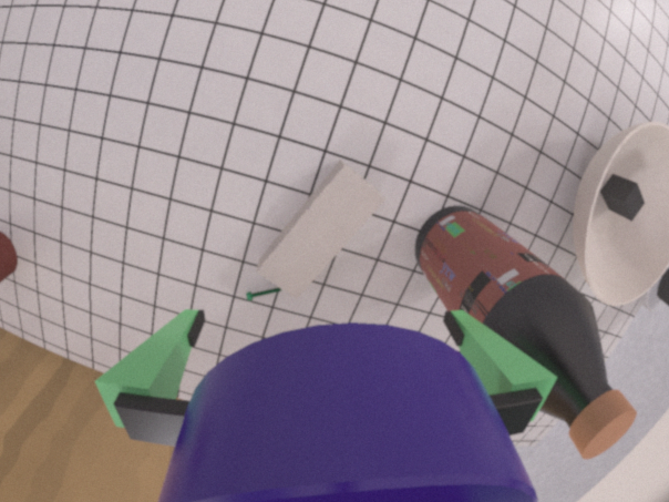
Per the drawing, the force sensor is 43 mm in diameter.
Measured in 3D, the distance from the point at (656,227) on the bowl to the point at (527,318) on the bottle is 290 mm.
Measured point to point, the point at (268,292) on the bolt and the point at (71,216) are 186 mm apart.
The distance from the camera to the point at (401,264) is 288 mm.
